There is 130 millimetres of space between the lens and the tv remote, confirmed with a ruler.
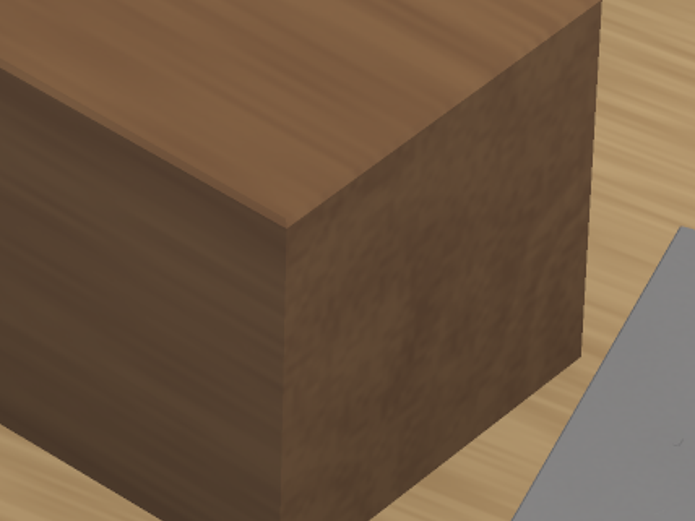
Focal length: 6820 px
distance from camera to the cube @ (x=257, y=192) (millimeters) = 742
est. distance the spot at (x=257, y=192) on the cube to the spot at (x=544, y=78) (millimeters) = 44
